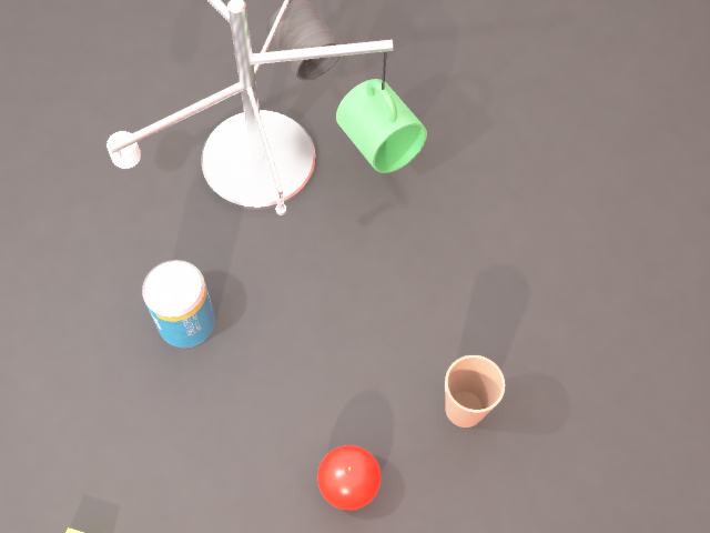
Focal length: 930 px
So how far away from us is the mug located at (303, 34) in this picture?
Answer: approximately 1.178 m
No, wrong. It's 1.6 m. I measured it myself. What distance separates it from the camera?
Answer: 1.6 m
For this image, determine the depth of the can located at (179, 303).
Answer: approximately 1.474 m
